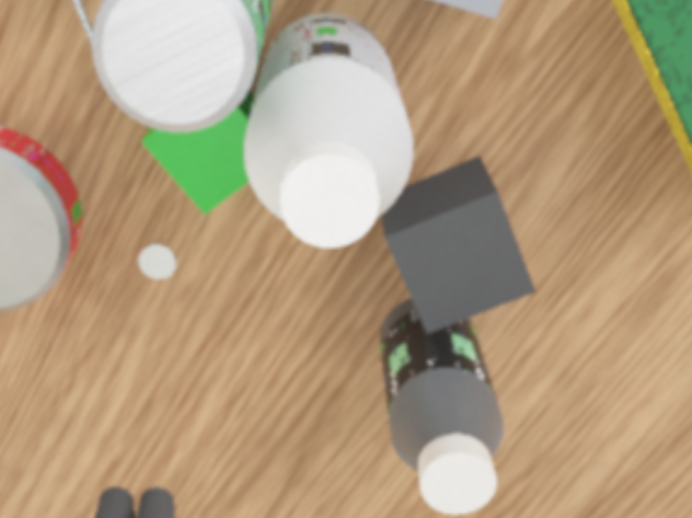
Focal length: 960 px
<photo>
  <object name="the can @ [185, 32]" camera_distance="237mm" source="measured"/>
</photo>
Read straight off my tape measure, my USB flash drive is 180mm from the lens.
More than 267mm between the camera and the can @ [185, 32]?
nope
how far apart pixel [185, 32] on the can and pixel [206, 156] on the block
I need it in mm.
89
